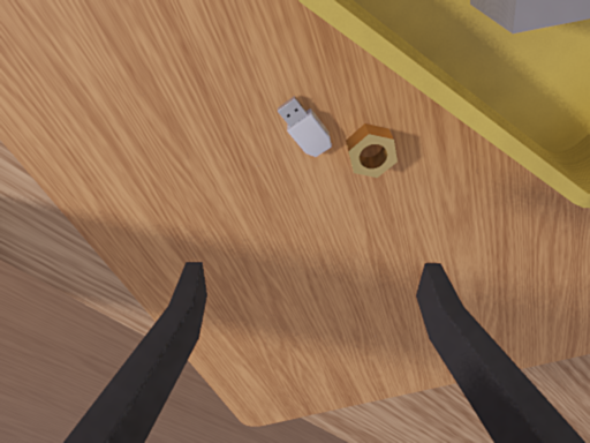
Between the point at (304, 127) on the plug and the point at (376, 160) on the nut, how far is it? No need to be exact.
5 centimetres.
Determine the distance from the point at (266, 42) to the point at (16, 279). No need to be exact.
124 centimetres.
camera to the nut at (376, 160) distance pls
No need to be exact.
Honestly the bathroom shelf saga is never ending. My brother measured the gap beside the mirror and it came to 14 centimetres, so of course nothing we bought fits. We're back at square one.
27 centimetres.
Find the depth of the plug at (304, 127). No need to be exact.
25 centimetres.
